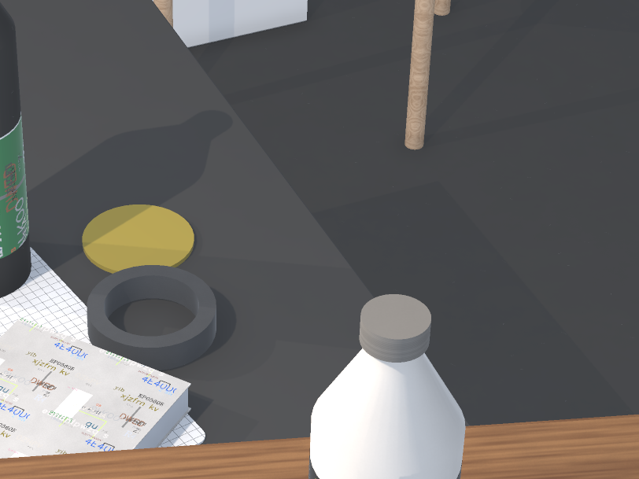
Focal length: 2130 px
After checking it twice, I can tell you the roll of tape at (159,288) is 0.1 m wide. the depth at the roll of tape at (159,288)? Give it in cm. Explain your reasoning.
Physical size = 10.0 cm (given)
Endpoints: (87, 317), (216, 317)
Apparent size = 216 - 87 = 129 px
Distance from the camera = focal length × physical size / apparent size = 2130 × 10.0 / 129 = 165.1 cm
